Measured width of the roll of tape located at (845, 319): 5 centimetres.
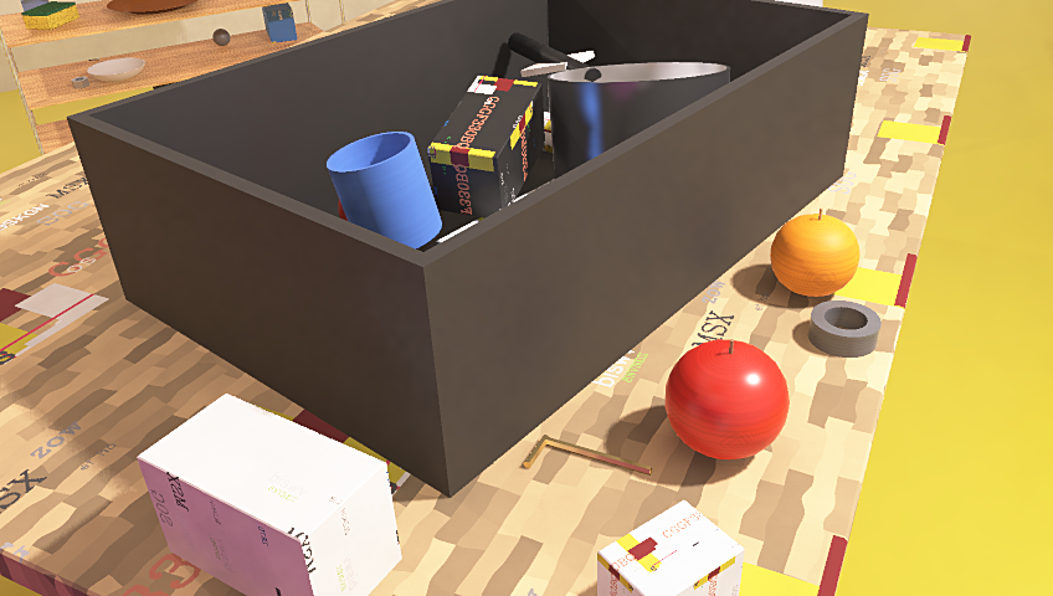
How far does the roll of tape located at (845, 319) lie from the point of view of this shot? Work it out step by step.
True span = 5.0 cm (as stated)
Edges: (810, 322), (878, 336)
Span in the image = √((878 - 810)² + (336 - 322)²) = 69 px
Focal length ≈ 900 px
Distance = focal length · true span / span in the image = 900 · 5.0 / 69 = 65.2 cm
